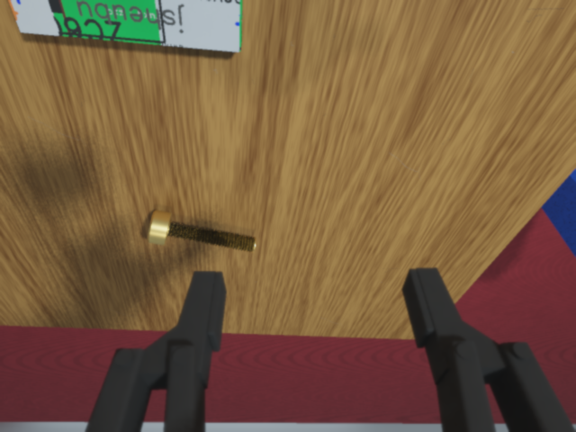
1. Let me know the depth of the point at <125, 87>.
262 mm
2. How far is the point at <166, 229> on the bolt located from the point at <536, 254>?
2226 mm
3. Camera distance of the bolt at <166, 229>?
332 mm
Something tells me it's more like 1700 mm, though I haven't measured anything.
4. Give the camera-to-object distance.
332 mm
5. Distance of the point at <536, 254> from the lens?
2026 mm
